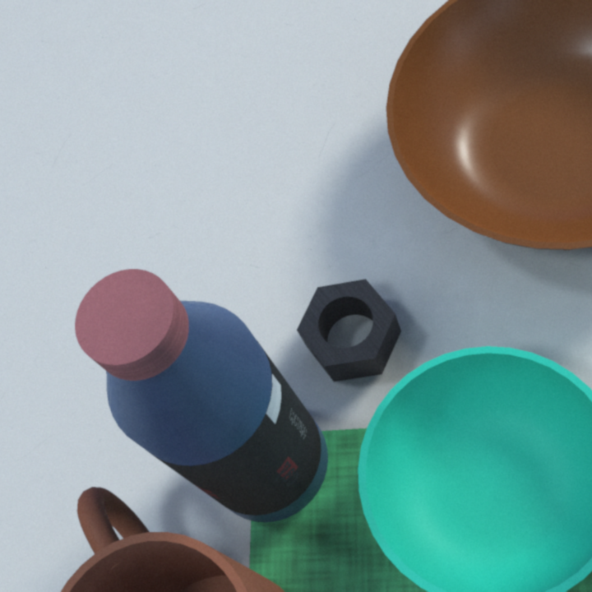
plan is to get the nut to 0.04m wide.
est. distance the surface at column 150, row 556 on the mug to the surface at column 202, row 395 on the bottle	0.084m
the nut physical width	0.039m
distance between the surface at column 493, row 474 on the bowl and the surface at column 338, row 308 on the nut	0.101m
